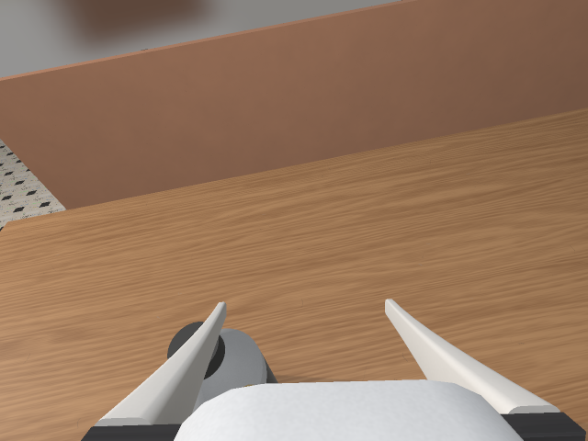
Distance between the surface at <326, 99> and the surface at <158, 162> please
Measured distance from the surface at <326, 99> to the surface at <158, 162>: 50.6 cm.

No need to estimate: it's 50.6 cm.

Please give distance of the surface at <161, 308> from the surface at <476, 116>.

98.9 cm

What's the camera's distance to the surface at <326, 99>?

That's 80 cm.

